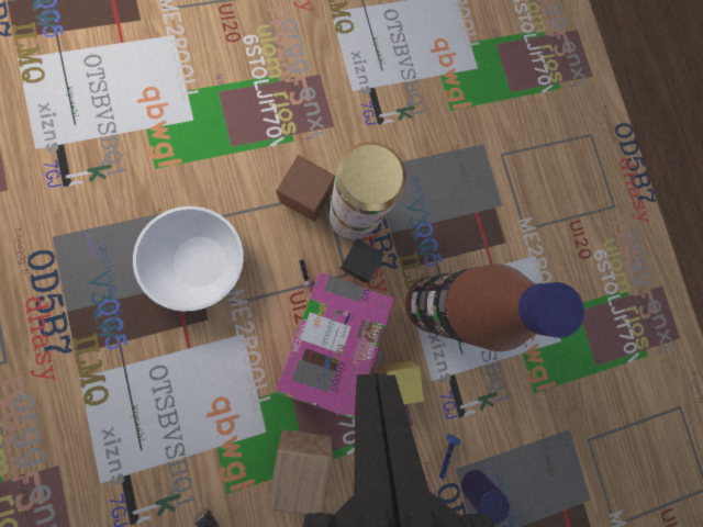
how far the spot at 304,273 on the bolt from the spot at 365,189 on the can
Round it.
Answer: 15 cm
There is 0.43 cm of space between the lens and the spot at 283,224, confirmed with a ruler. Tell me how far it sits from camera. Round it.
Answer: I think there's been a mix-up: it looks like 37 cm, not 0.43 cm.
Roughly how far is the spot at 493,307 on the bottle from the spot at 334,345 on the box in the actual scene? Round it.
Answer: 16 cm
